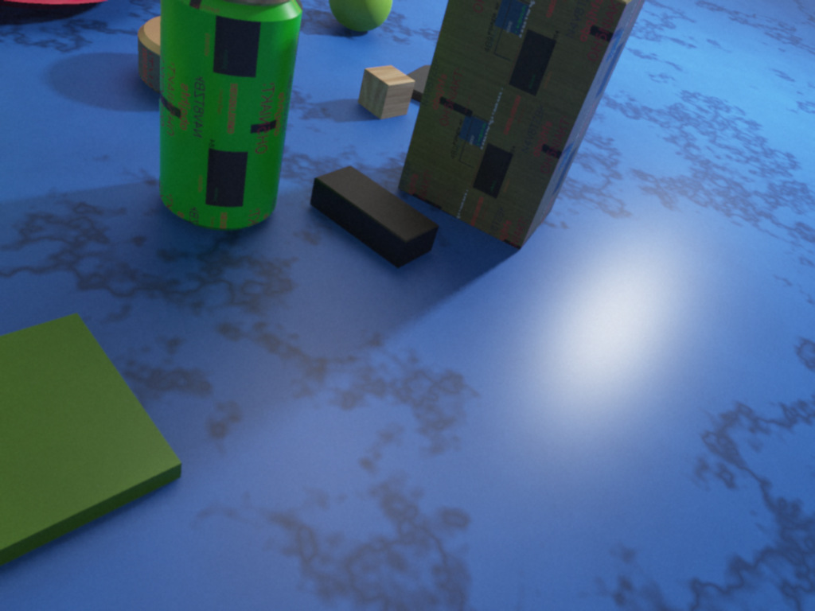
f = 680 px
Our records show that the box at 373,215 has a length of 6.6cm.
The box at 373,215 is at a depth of 32.1cm.
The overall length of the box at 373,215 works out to 6.6cm.
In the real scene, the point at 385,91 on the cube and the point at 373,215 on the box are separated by 13.9cm, point to point.
